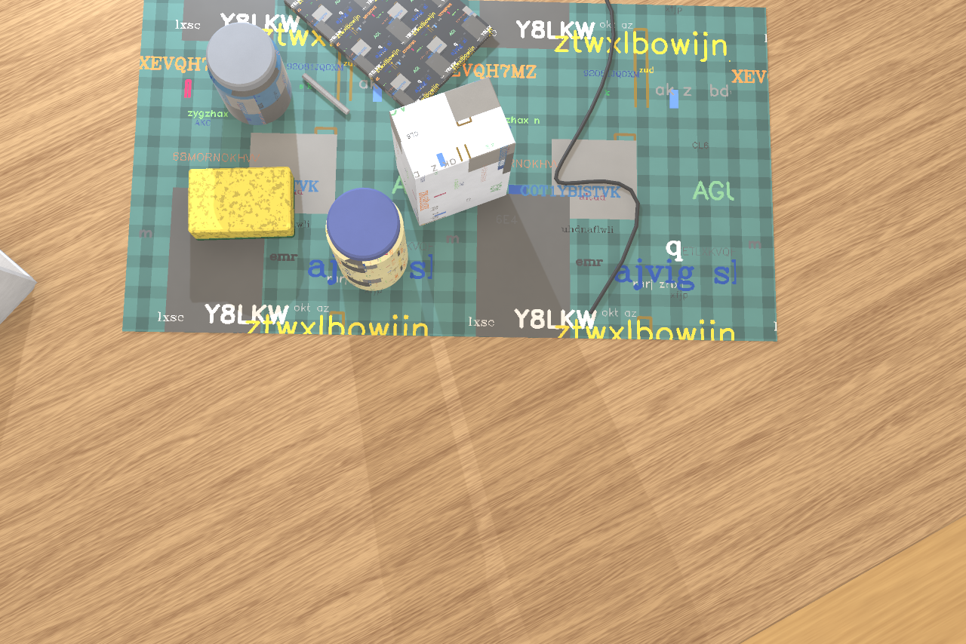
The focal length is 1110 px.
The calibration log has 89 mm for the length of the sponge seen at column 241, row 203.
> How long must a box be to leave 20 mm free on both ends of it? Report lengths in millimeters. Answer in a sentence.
That would be 129 mm.
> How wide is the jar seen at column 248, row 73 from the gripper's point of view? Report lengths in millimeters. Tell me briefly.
59 mm
